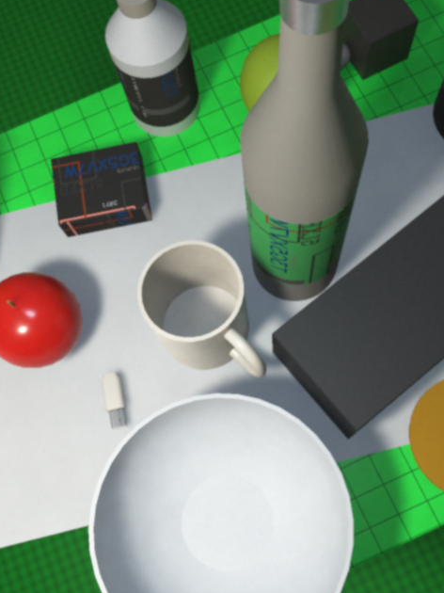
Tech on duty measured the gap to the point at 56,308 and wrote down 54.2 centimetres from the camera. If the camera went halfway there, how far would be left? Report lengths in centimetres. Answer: Going by the figure you gave, it's 27.1 centimetres.
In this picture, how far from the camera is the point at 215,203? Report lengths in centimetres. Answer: The depth is 64.3 centimetres.
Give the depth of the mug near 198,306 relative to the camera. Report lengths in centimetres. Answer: Depth: 60.2 centimetres.
